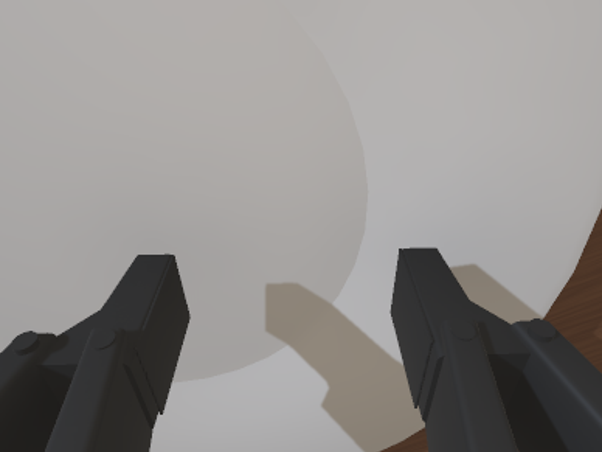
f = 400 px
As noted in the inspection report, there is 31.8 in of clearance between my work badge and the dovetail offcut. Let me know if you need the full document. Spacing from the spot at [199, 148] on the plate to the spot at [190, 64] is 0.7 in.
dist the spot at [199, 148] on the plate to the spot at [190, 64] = 0.7 in
